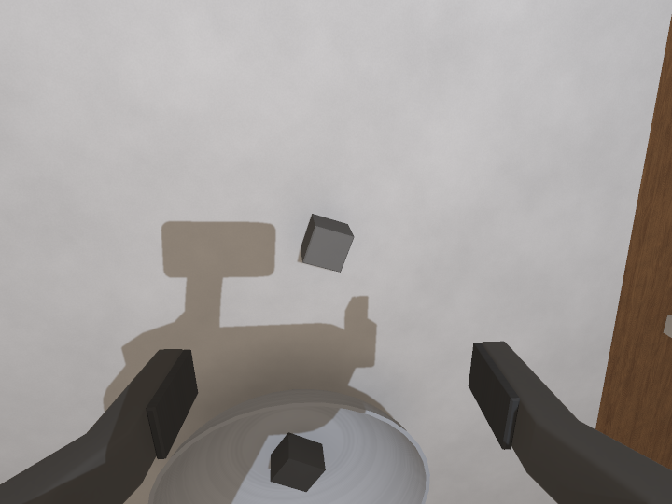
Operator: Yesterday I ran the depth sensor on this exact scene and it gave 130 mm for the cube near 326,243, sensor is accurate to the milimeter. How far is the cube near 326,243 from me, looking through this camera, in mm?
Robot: 130 mm
